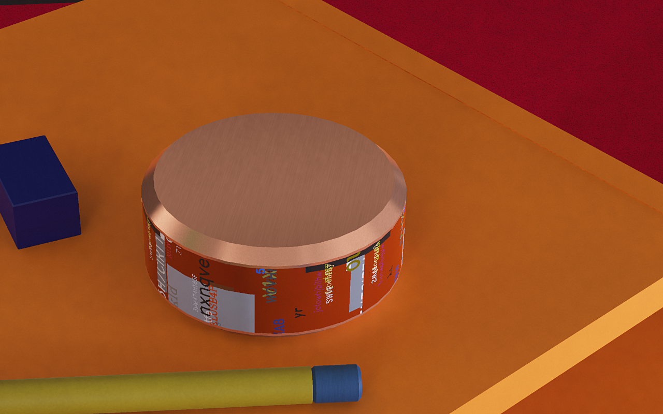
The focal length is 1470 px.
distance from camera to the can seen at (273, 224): 44.8 centimeters
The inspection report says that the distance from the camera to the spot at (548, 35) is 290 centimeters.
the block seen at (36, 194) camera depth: 48.7 centimeters
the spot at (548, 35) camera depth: 290 centimeters
